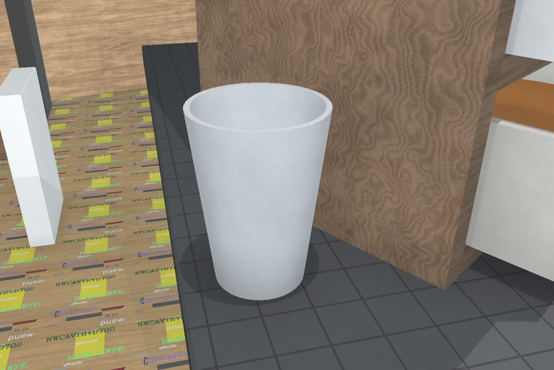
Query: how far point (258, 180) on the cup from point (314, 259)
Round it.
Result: Approx. 10 centimeters.
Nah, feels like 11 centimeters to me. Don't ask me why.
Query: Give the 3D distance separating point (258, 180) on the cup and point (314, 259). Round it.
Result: Approx. 10 centimeters.
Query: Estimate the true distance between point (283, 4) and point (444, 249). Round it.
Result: Approx. 17 centimeters.
